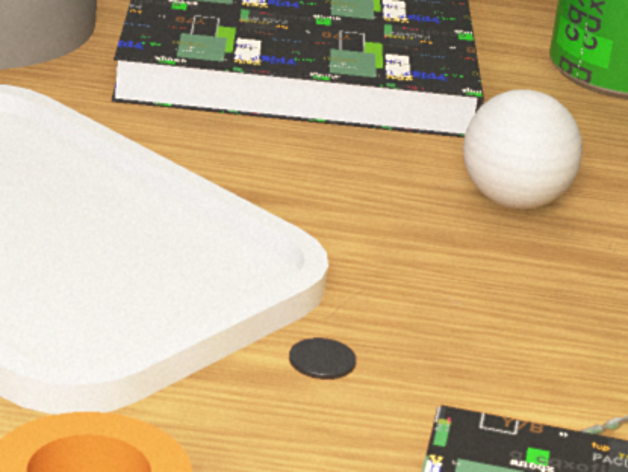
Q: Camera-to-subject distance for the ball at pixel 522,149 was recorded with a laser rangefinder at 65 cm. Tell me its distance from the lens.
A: 65 cm
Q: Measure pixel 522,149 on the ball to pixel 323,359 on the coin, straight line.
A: 12.6 cm
